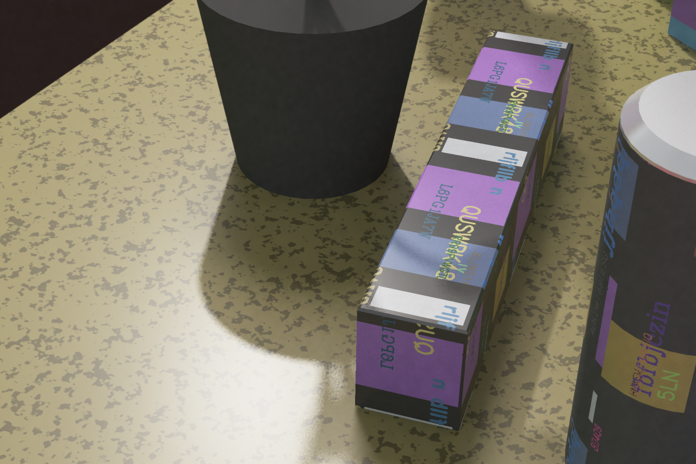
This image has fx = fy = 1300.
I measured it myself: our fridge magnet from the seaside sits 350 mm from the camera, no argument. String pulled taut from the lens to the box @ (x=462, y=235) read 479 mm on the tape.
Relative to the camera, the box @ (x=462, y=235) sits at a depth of 479 mm.
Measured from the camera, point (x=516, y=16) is 715 mm away.
